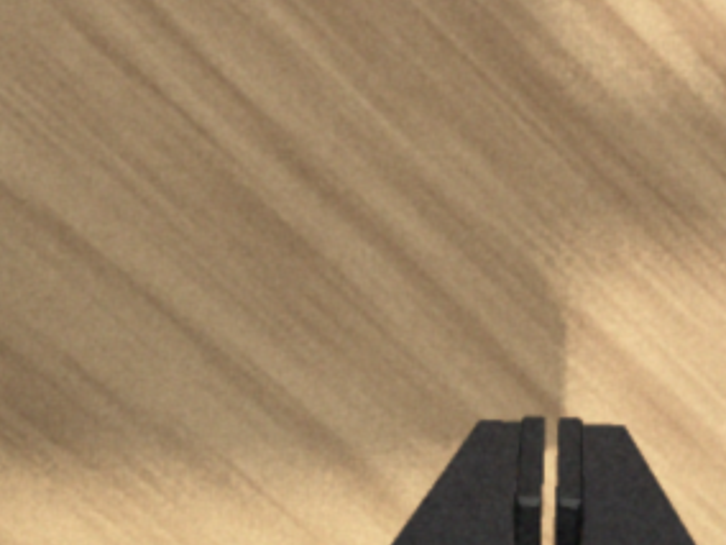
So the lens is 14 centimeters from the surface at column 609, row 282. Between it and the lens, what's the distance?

14 centimeters

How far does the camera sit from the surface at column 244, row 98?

approximately 13.9 centimeters

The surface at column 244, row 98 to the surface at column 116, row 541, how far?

approximately 4.6 centimeters

